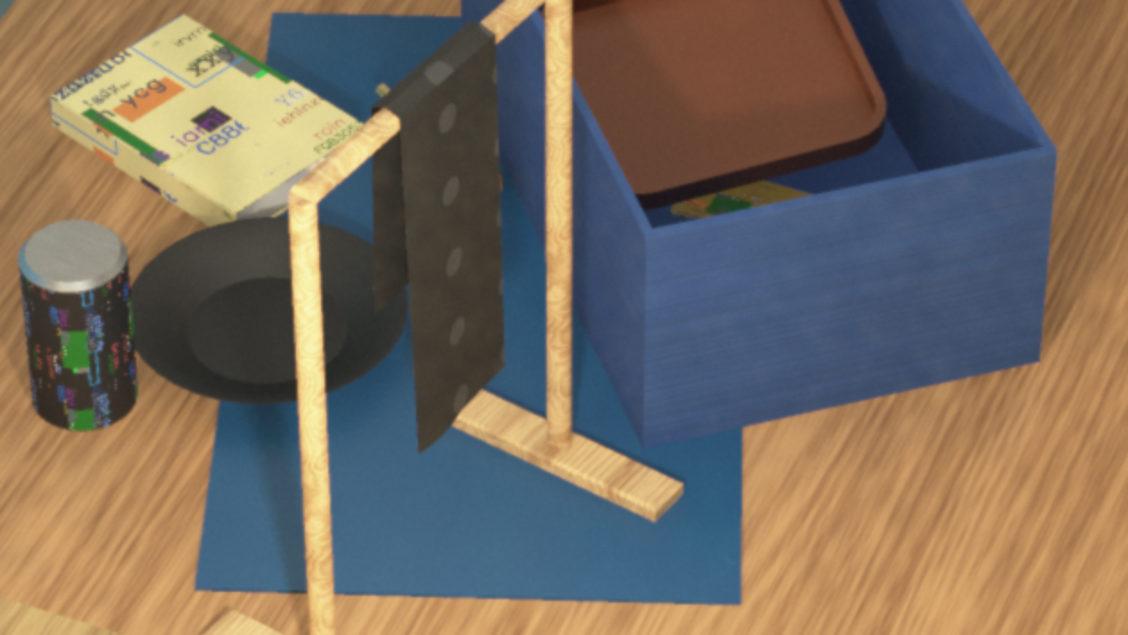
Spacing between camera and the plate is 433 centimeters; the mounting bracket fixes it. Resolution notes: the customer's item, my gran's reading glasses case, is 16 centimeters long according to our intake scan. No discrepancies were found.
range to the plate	433 centimeters
